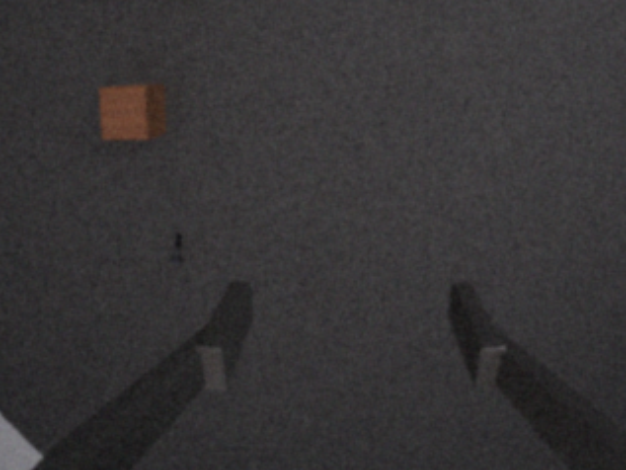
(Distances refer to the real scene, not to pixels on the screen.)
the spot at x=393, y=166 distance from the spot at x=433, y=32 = 7.8 cm
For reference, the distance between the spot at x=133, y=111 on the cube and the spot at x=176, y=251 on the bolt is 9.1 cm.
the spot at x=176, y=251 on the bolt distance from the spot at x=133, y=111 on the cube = 9.1 cm
